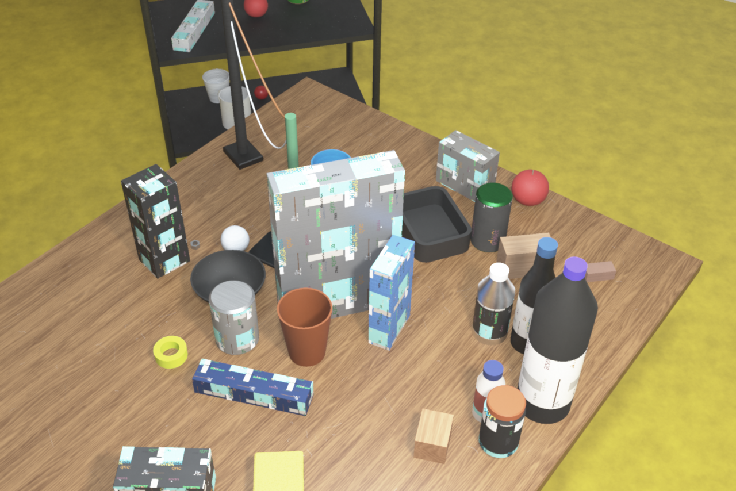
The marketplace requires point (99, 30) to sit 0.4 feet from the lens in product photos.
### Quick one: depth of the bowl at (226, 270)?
~5.4 feet

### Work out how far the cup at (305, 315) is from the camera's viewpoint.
~5 feet

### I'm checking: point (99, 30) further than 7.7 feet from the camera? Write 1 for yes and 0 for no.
1

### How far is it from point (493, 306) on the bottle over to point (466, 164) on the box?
~1.3 feet

